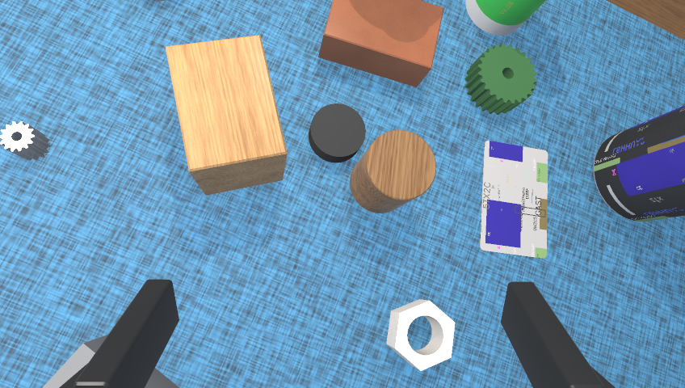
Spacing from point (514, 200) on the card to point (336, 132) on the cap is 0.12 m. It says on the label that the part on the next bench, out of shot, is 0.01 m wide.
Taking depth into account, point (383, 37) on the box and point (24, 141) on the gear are 0.19 m apart.
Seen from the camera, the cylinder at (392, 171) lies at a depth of 0.21 m.
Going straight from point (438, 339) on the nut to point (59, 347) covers 0.19 m.
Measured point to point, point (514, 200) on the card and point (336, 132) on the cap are 0.12 m apart.
